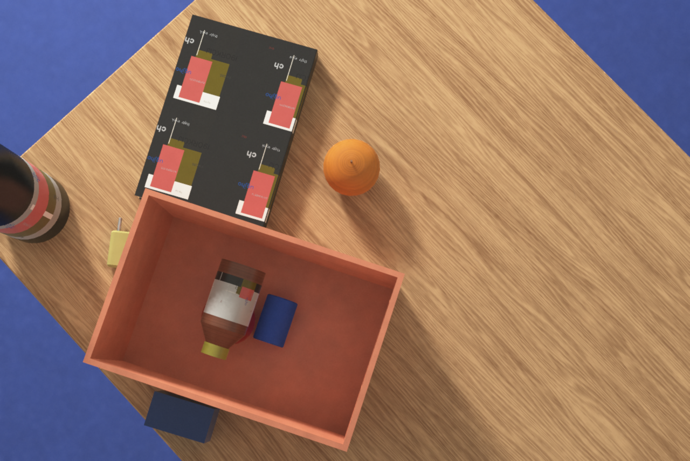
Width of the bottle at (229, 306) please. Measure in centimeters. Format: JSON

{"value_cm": 5}

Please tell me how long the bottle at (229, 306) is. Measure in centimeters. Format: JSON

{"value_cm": 11}

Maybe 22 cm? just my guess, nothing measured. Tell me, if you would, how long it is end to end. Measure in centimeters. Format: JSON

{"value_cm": 11}

